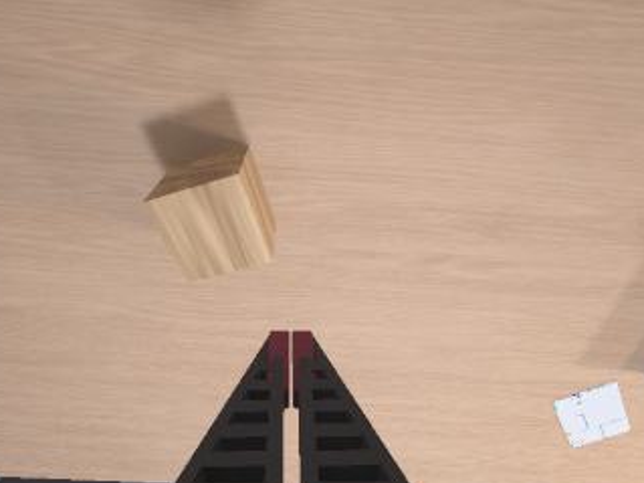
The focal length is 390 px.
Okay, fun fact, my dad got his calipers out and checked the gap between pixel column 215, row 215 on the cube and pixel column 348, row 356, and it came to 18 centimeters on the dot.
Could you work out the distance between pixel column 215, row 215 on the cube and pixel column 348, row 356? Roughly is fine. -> 18 centimeters
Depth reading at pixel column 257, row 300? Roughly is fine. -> 28 centimeters
